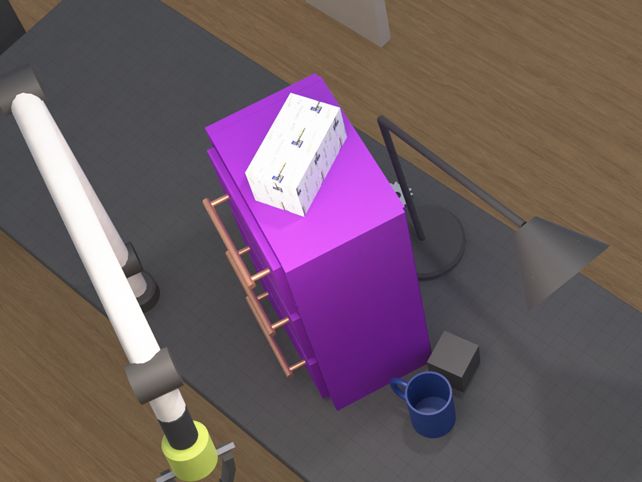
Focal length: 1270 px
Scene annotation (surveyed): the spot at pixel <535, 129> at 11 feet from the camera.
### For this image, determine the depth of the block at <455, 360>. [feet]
6.6

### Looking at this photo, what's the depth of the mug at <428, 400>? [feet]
6.7

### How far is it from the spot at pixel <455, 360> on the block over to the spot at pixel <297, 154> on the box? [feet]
1.7

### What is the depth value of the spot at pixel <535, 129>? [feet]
11

